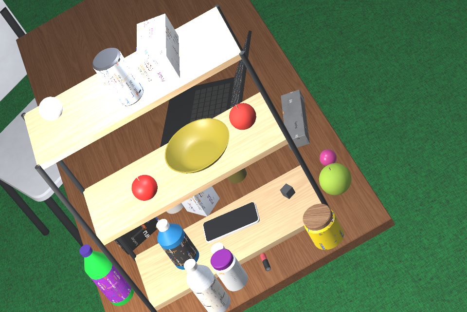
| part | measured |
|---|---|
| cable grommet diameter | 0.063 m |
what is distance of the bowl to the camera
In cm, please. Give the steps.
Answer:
Actual size ≈ 16.6 cm
Opposite edges: (168, 165), (226, 126)
Size in the image = √((226 − 168)² + (165 − 126)²) = 70 px
Focal length ≈ 1130 px
Distance from the camera = focal length × actual size / size in the image = 1130 × 16.6 / 70 = 268.0 cm
